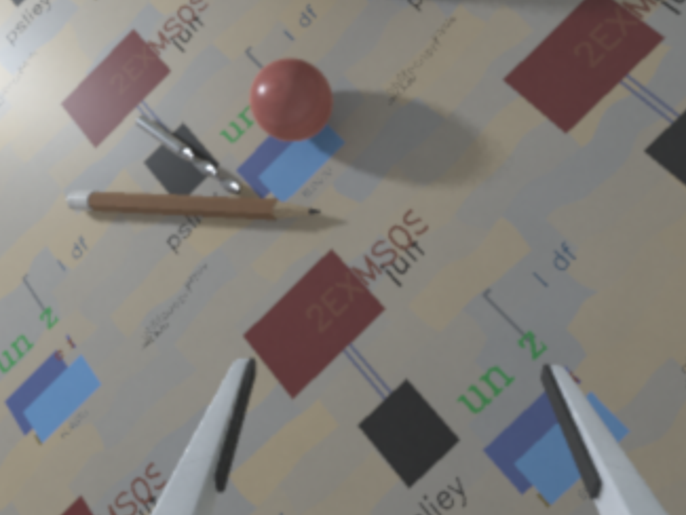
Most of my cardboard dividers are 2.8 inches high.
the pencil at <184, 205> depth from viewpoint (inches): 10.3
